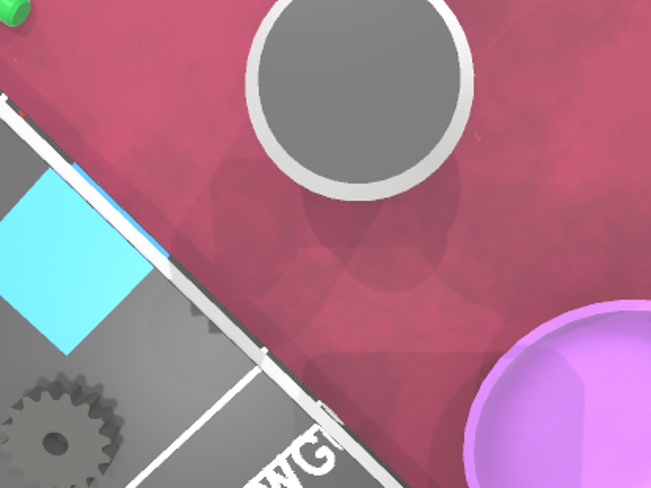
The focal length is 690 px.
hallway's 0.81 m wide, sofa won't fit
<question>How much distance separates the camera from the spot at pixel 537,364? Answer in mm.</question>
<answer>201 mm</answer>
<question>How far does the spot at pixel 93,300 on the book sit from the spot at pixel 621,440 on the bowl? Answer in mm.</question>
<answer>161 mm</answer>
